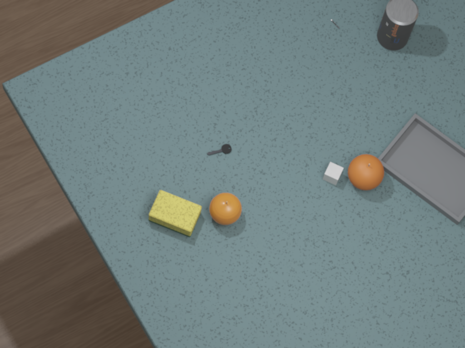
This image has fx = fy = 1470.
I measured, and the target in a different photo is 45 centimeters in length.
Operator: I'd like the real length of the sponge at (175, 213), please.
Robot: 9 centimeters
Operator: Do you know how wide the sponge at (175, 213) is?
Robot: 6 centimeters
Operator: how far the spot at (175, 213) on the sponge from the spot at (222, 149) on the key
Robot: 18 centimeters
